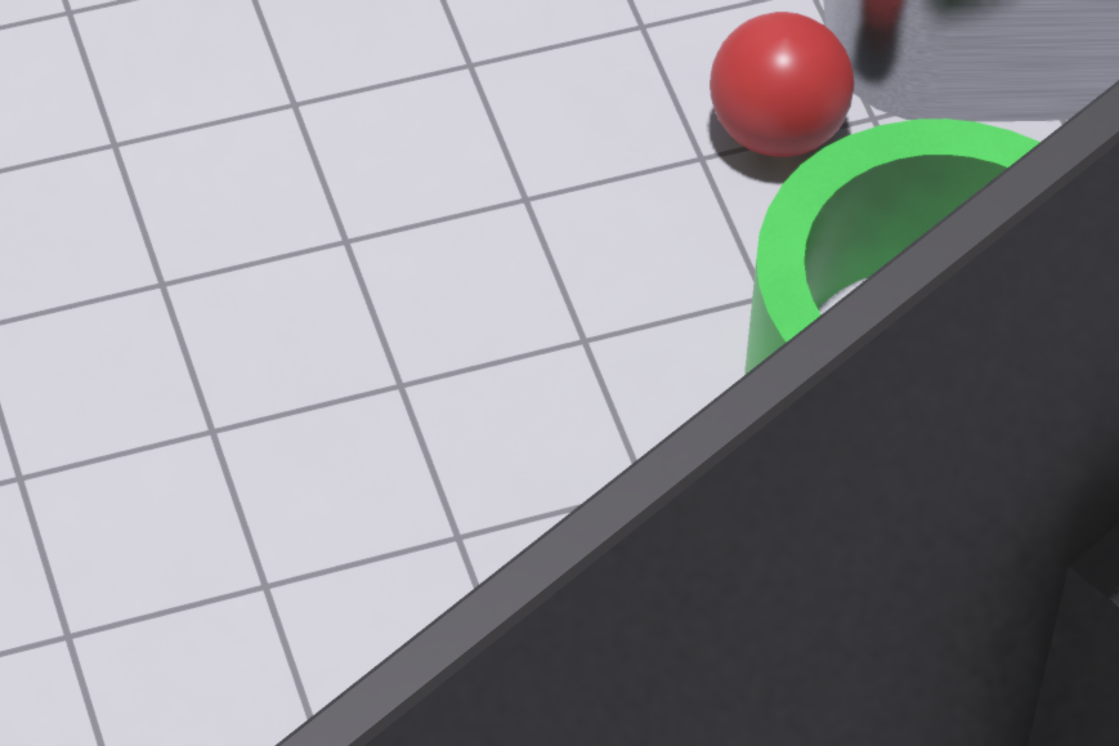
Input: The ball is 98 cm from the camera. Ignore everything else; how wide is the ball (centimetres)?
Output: 3.6
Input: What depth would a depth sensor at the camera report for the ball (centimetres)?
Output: 98
